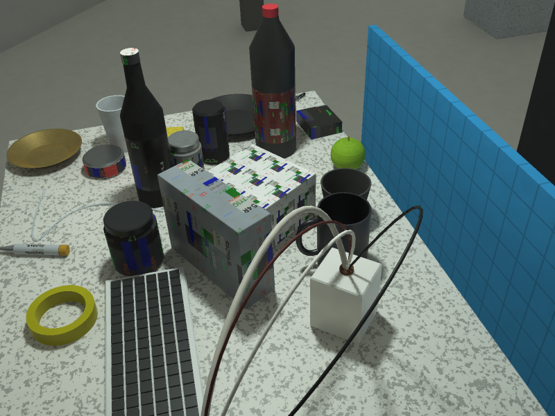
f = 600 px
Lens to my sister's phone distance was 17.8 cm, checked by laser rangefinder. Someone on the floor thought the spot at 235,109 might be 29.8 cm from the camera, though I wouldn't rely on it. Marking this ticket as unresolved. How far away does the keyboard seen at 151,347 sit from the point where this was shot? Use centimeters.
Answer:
86.5 cm
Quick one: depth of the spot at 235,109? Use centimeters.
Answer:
142.7 cm
